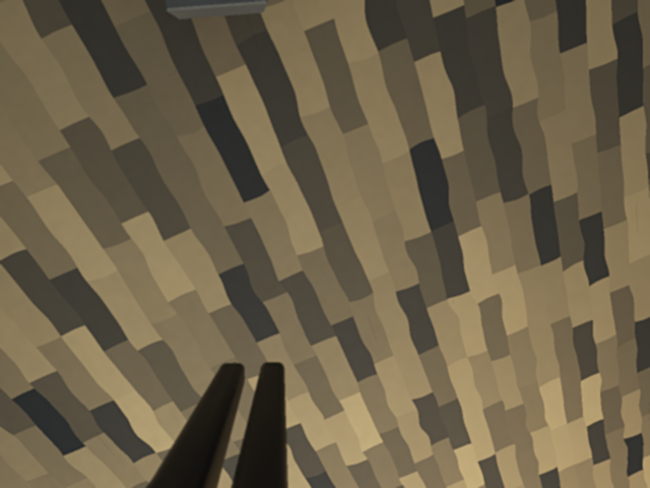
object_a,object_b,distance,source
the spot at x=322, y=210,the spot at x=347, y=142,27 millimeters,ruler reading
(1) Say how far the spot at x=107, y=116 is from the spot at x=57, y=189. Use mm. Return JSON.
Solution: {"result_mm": 31}
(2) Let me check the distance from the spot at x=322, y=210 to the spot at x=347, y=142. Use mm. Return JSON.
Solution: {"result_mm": 27}
